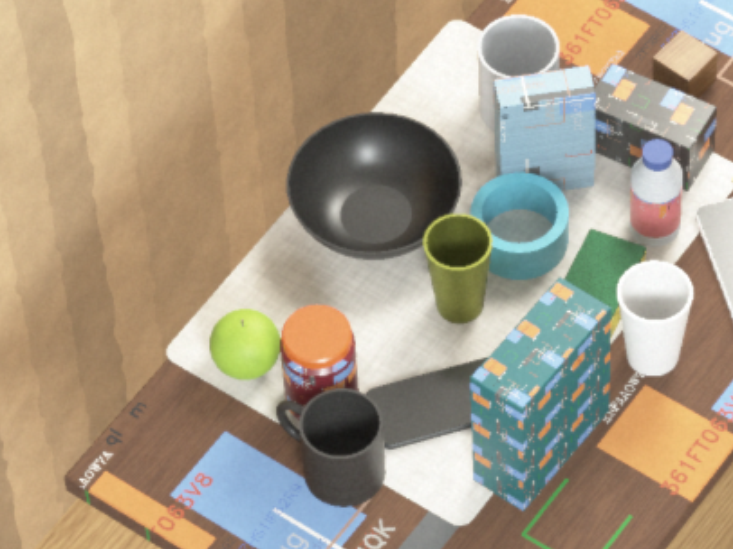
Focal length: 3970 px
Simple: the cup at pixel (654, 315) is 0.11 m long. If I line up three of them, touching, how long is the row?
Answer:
0.33 m
